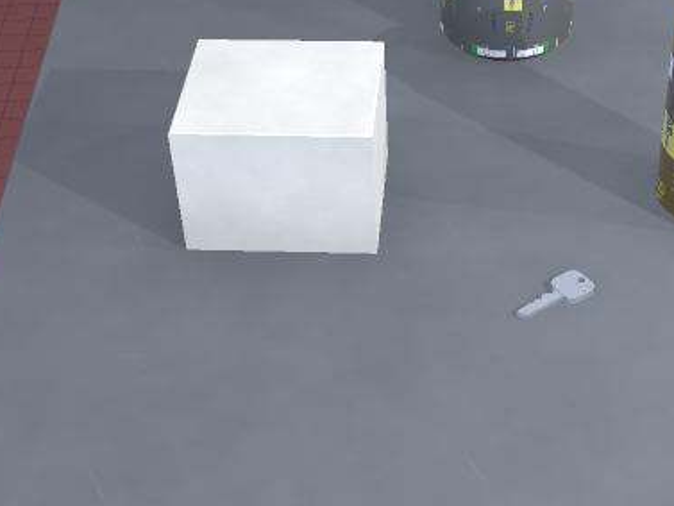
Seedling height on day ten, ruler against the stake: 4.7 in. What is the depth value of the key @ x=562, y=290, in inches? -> 27.5 in
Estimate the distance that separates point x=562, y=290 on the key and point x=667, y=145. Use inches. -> 3.9 in
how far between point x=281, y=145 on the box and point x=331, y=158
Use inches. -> 1 in
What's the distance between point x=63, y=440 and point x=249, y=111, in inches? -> 7.5 in
